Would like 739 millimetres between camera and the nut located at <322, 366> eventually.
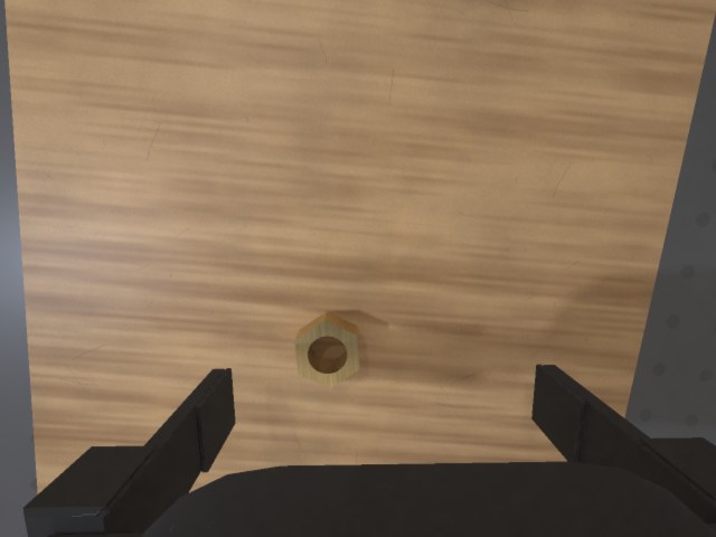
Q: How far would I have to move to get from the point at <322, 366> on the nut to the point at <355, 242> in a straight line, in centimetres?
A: 5.6 centimetres
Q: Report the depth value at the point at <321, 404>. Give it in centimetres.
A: 15.8 centimetres
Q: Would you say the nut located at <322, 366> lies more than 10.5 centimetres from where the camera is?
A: yes
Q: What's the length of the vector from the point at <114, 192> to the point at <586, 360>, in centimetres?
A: 22.1 centimetres
